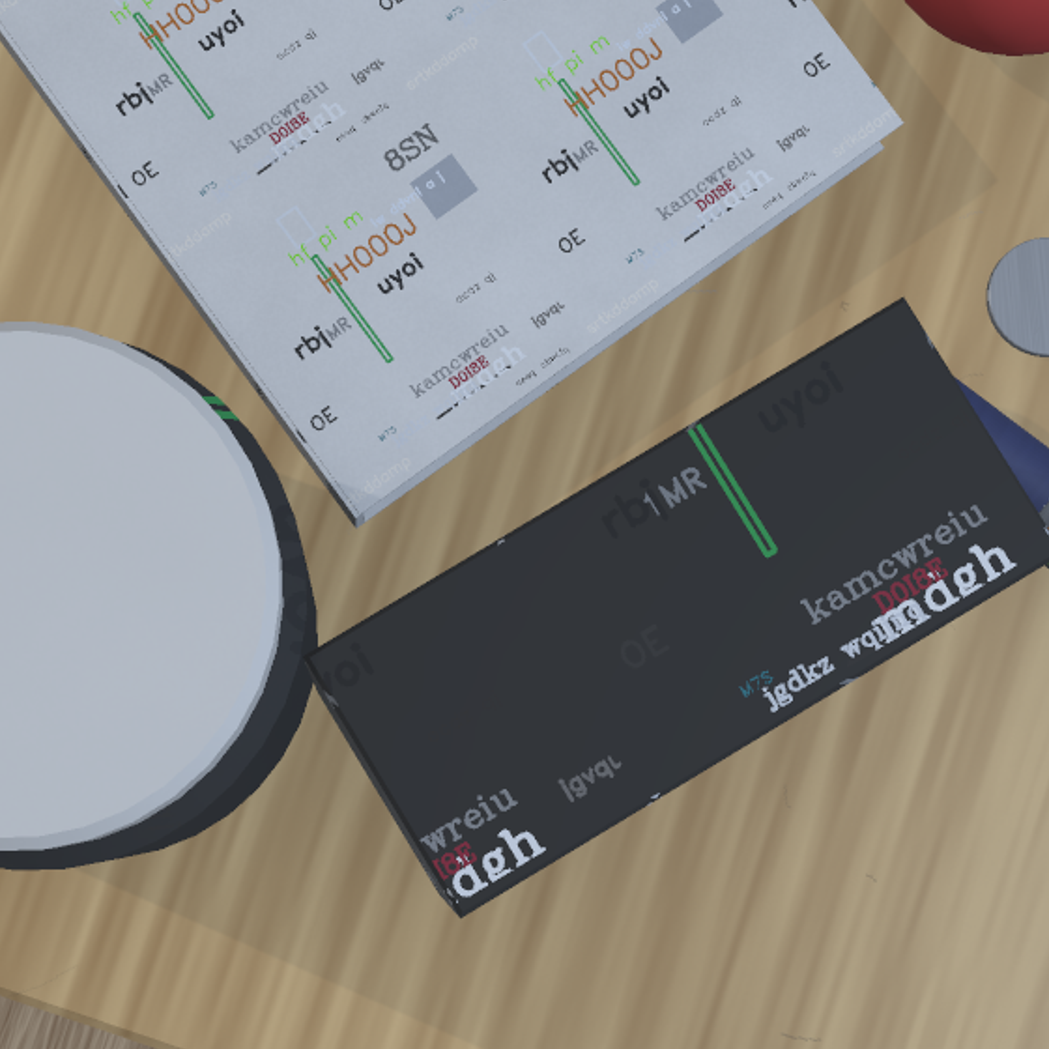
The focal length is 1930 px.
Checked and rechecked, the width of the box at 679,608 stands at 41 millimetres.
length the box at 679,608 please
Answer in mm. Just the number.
97
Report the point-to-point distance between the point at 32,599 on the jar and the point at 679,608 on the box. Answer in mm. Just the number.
87
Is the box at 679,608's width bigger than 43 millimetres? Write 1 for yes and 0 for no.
0
